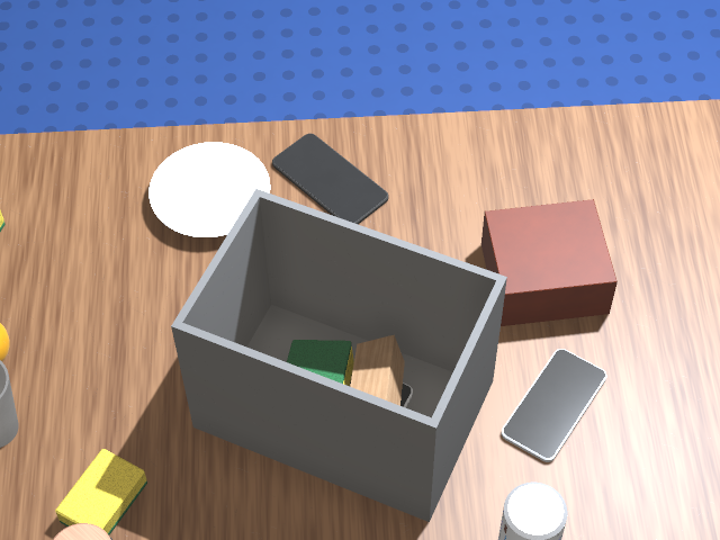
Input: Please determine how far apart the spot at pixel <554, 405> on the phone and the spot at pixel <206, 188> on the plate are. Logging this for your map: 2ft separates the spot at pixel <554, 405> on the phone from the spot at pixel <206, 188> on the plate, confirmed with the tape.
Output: 2ft
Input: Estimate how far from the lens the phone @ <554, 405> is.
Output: approximately 6.1ft
